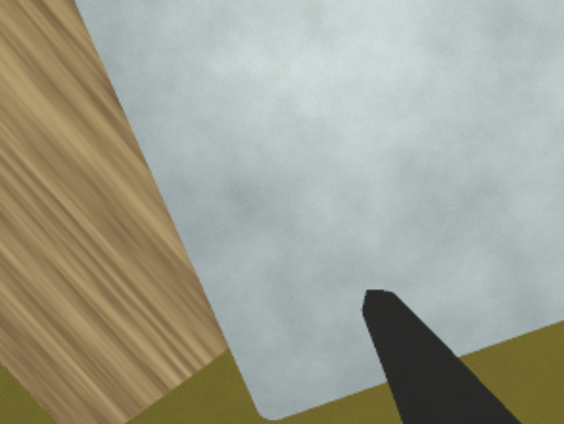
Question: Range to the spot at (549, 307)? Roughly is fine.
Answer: 0.34 m

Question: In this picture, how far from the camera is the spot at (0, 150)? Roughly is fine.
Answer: 0.28 m

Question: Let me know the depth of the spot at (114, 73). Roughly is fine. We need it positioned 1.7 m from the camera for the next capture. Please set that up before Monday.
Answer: 0.28 m

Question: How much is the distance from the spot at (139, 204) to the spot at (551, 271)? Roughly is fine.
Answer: 0.21 m

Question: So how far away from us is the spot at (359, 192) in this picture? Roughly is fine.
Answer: 0.31 m

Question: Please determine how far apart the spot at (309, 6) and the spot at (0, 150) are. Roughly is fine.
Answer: 0.16 m

